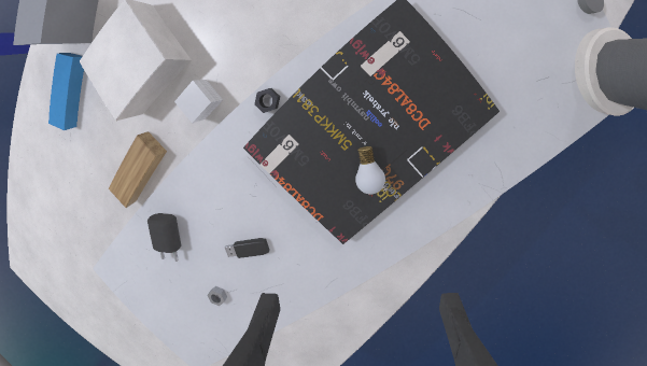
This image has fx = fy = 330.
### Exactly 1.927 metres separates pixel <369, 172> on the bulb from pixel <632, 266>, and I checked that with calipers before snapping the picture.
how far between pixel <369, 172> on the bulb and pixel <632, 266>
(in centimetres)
192.7 centimeters

